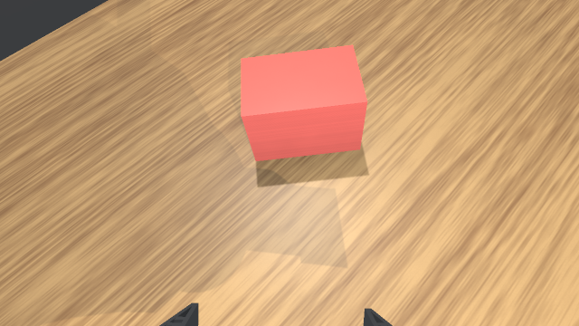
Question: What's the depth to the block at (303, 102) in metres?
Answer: 0.22 m

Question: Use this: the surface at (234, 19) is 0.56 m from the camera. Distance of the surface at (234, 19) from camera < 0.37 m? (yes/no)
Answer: No

